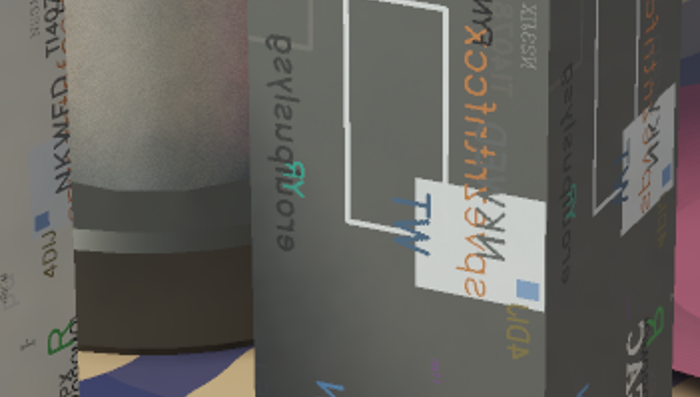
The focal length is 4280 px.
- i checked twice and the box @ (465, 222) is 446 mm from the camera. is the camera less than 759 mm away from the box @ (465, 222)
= yes
